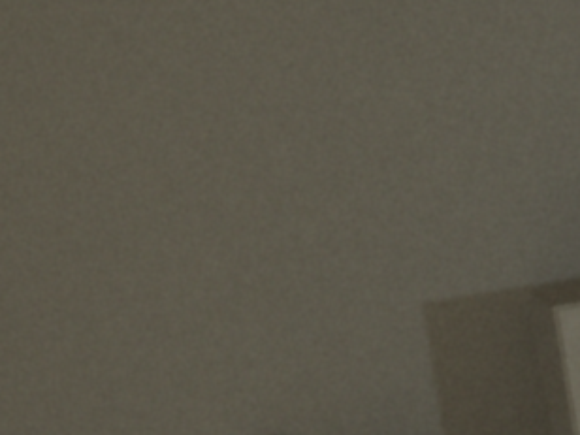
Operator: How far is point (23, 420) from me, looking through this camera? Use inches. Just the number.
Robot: 9.1
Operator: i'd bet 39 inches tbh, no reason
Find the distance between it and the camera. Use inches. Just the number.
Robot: 9.1
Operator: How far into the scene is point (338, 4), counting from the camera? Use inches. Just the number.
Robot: 8.8
